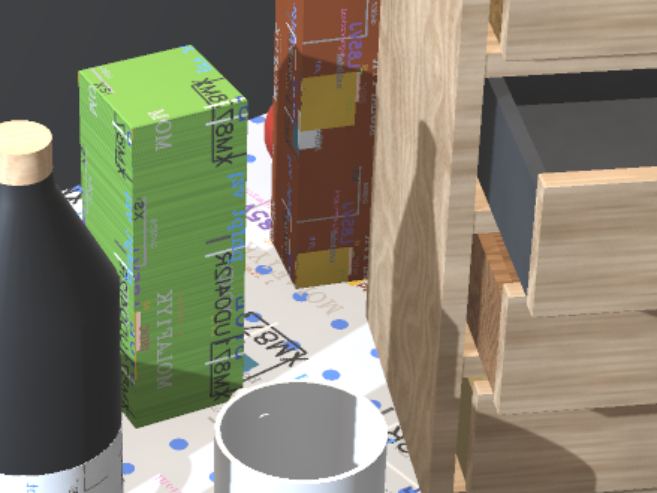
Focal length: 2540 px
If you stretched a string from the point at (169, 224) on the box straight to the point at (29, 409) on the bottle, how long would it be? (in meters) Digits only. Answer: 0.263
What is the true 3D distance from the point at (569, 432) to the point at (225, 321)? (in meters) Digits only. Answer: 0.212
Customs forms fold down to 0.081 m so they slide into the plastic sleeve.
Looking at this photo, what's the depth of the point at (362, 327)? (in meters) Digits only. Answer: 1.554
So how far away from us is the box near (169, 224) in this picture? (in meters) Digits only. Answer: 1.396
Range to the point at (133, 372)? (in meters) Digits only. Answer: 1.439
